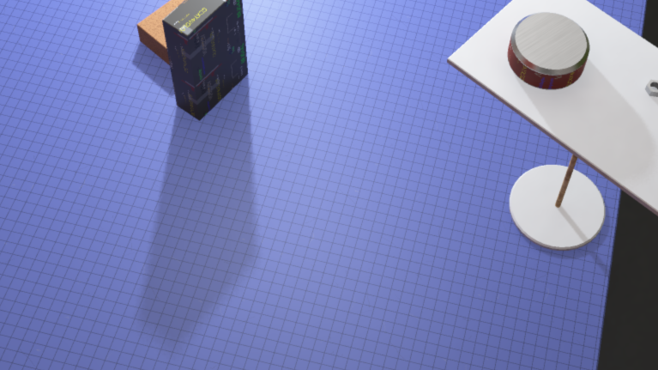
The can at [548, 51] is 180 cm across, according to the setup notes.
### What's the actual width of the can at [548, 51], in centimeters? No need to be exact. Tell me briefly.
That 180 cm doesn't fit this picture. I'd estimate 8 cm.

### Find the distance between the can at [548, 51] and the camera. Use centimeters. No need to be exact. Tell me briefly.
I'd estimate 119 cm.

